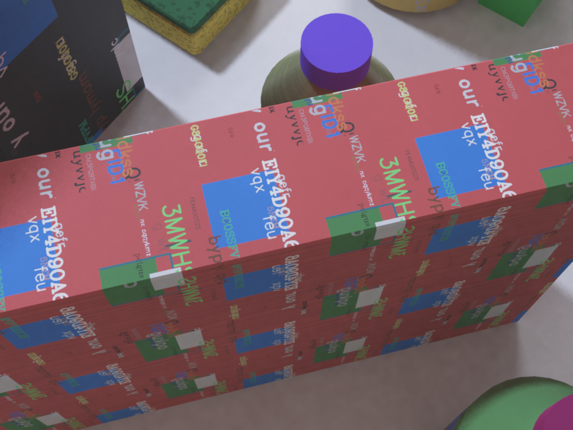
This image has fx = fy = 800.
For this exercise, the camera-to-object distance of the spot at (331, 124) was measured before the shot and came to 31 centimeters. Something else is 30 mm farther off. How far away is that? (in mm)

340 mm

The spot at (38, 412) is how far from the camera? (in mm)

406 mm

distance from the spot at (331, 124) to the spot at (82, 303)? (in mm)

114 mm

